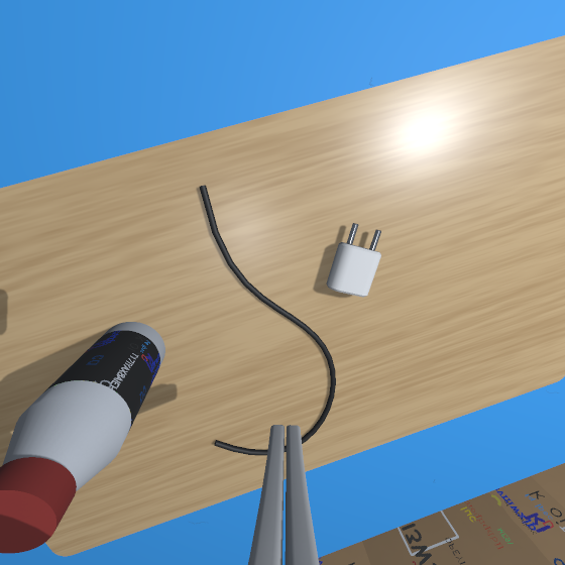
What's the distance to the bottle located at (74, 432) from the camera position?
Around 12 cm

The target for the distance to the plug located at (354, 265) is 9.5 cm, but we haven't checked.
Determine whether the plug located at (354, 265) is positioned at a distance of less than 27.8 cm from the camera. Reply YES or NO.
YES

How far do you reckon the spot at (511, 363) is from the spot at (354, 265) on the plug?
Around 20.8 cm

